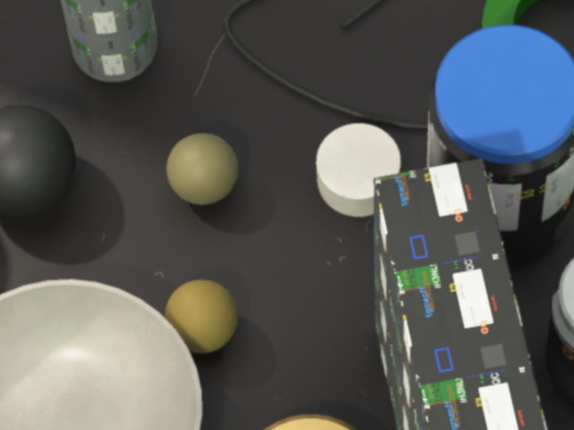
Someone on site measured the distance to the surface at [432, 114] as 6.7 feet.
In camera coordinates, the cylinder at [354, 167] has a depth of 7.2 feet.
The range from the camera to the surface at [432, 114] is 6.7 feet.
